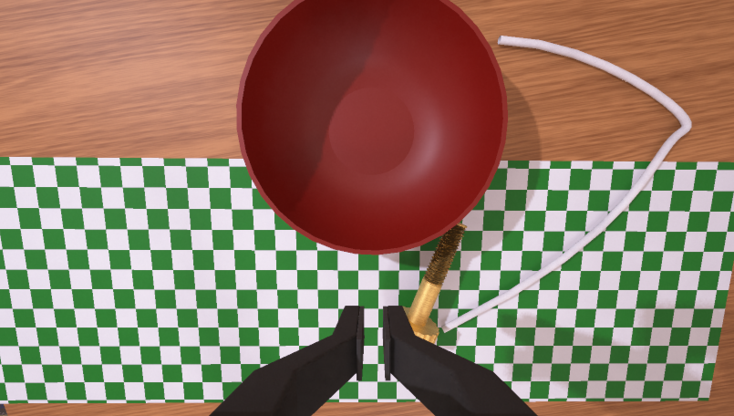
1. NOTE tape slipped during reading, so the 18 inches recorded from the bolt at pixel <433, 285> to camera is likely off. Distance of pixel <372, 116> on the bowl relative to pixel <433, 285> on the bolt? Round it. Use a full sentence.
A straight line from pixel <433, 285> on the bolt to pixel <372, 116> on the bowl would be 5 inches long.
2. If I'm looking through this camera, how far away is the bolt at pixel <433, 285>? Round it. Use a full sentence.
The bolt at pixel <433, 285> sits 9 inches from the camera.
